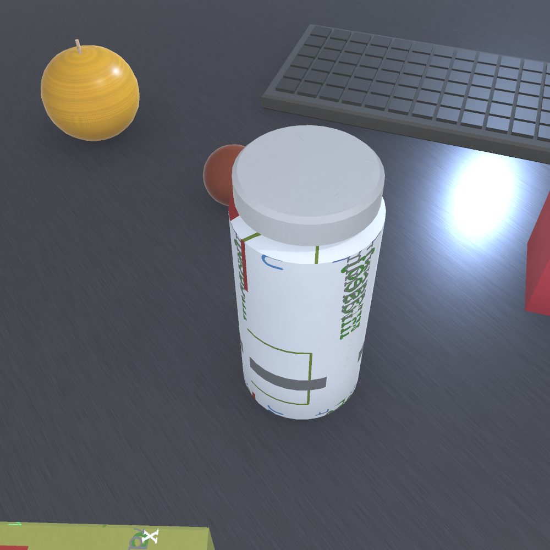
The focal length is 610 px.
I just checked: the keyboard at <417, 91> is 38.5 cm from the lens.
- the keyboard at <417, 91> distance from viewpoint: 38.5 cm
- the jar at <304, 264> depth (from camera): 17.4 cm
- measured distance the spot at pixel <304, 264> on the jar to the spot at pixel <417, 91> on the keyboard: 25.2 cm
